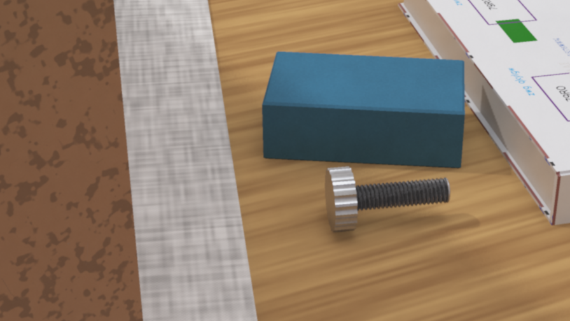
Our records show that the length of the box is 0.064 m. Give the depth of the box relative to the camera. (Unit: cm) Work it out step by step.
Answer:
True size = 6.4 cm (from the question)
Opposite edges: (262, 104), (464, 114)
Size in the image = sqrt((464 - 262)**2 + (114 - 104)**2) = 202 px
Focal length ~ 1260 px
Distance = focal length * true size / size in the image = 1260 * 6.4 / 202 = 39.9 cm
